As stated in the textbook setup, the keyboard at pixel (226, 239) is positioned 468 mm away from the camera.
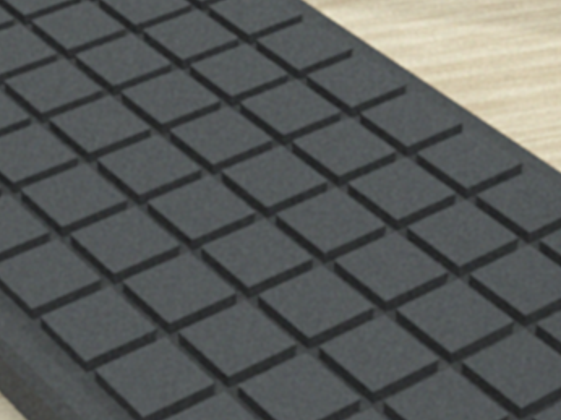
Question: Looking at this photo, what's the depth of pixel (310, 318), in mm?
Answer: The depth is 445 mm.

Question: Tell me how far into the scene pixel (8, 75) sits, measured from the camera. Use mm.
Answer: The camera is 526 mm from pixel (8, 75).

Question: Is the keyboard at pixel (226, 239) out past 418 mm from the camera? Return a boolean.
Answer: True

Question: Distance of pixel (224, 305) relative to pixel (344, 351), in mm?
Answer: I get 32 mm.

